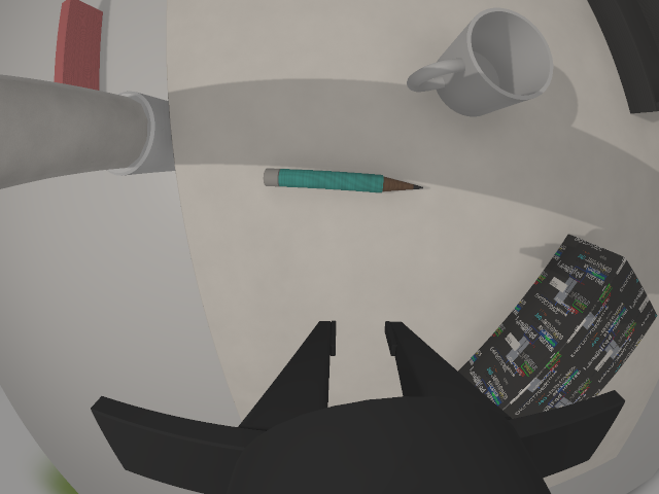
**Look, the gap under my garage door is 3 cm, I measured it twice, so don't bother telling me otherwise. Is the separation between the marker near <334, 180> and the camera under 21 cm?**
no

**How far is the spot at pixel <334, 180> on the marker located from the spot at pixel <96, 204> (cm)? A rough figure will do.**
160 cm

